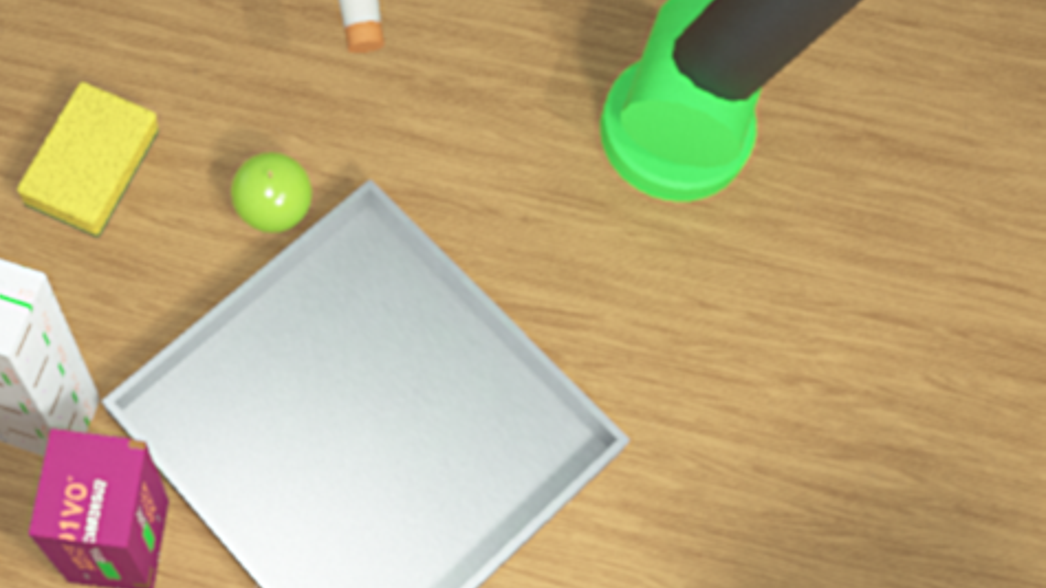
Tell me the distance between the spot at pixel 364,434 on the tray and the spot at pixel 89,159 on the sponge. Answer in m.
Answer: 0.33 m
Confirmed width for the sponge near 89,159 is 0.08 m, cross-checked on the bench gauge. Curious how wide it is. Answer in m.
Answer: 0.08 m
